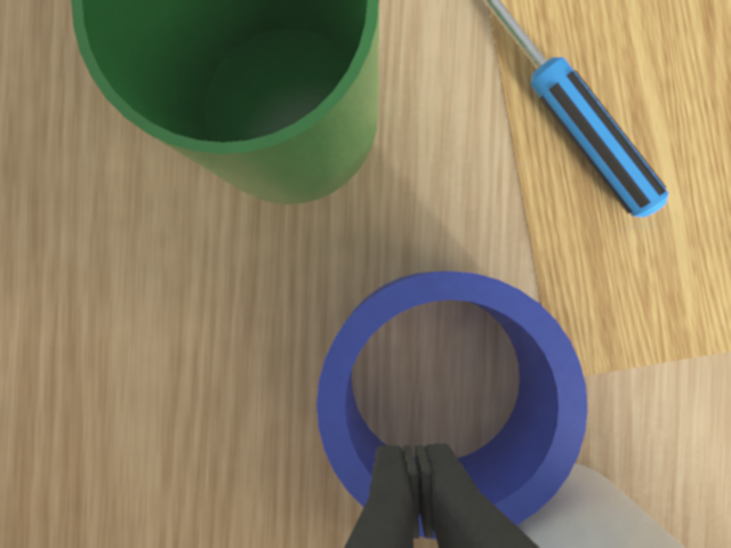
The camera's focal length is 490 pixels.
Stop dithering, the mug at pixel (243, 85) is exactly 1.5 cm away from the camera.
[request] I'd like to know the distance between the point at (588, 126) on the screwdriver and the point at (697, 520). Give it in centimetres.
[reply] about 18 cm
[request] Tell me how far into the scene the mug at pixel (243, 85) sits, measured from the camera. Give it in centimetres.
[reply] Roughly 22 cm. The 1.5 cm figure must have the wrong number or unit.
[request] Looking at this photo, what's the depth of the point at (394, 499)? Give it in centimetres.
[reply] about 9 cm
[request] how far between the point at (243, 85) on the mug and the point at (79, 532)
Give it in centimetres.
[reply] about 22 cm
